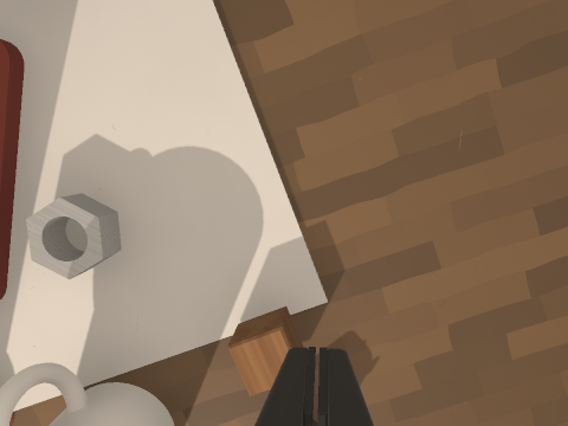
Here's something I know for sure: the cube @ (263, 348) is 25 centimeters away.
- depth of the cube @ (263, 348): 25 centimeters
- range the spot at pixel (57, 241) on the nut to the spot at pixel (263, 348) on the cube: 15 centimeters
